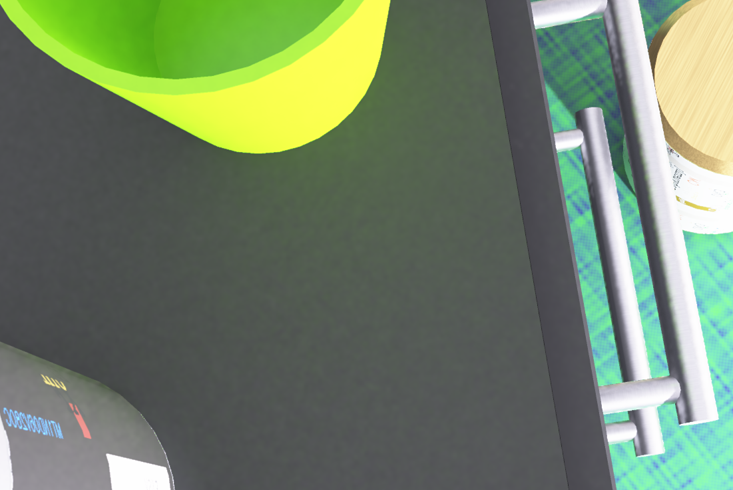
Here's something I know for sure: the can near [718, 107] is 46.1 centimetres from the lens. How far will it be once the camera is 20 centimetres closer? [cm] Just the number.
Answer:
26.1
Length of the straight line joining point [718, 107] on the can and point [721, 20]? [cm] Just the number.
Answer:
2.8
